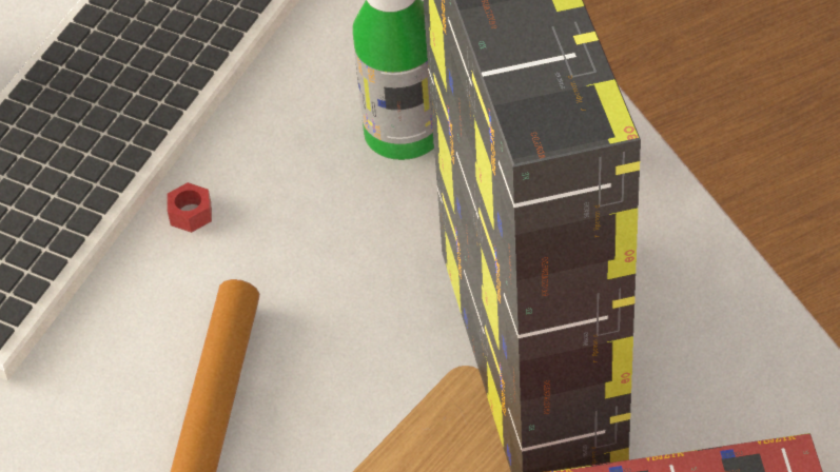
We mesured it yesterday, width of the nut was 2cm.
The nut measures 2cm across.
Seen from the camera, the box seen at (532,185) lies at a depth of 72cm.
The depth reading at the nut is 99cm.
